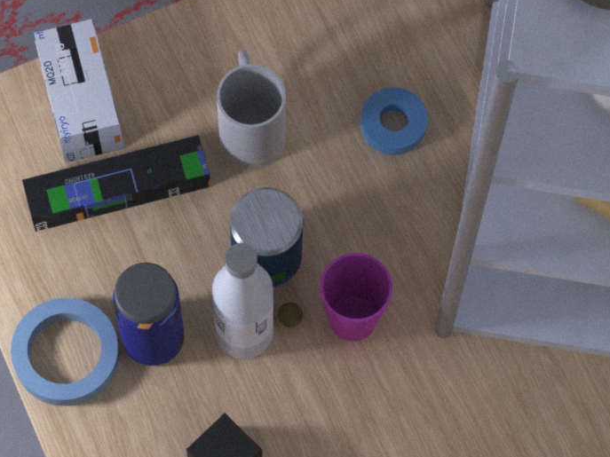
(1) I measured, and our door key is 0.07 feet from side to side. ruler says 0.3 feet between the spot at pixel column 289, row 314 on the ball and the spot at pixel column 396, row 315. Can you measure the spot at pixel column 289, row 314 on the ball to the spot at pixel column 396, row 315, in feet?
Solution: 0.3 feet
